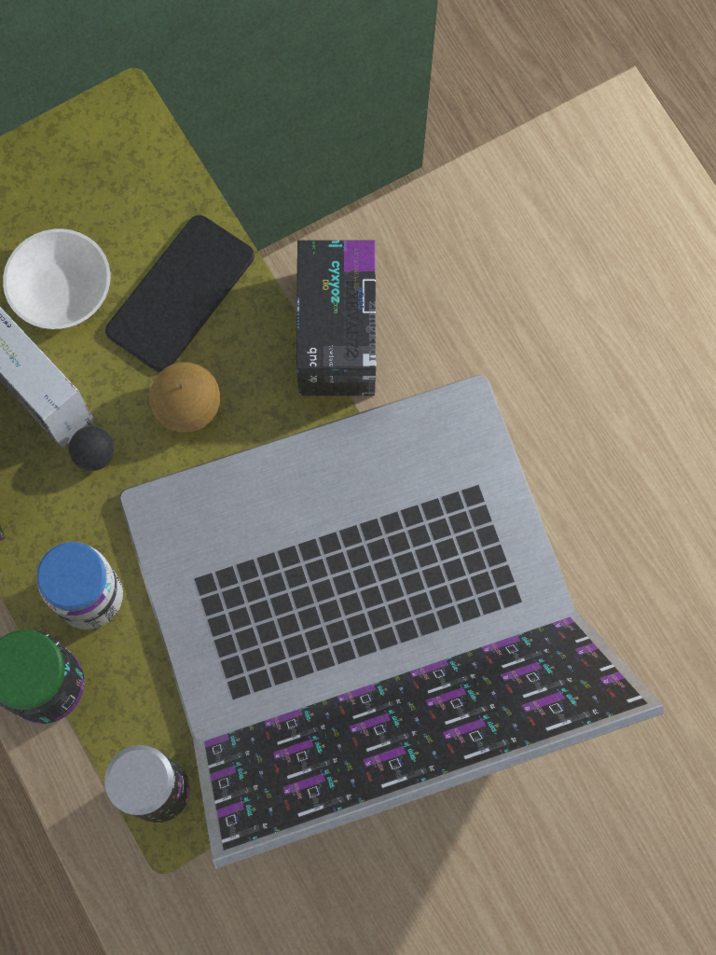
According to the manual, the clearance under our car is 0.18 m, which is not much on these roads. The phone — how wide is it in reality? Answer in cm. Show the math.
Depth ~ 144.4 cm
Endpoints: (150, 270), (209, 315)
Apparent size = sqrt((209 - 150)**2 + (315 - 270)**2) = 74 px
Focal length ~ 1580 px
Actual size = depth * apparent size / focal length = 144.4 * 74 / 1580 = 6.8 cm
